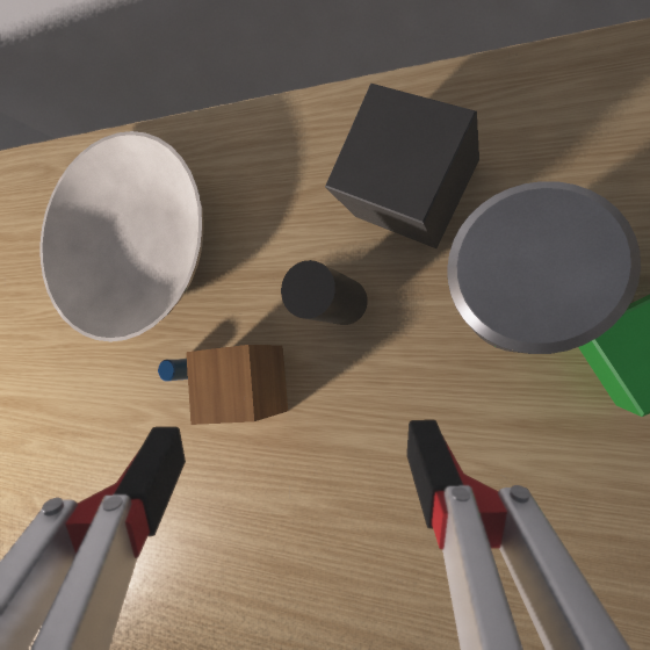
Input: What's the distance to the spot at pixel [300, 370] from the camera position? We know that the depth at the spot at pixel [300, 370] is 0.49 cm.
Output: 0.49 cm can't be right. It looks like about 32.5 cm.
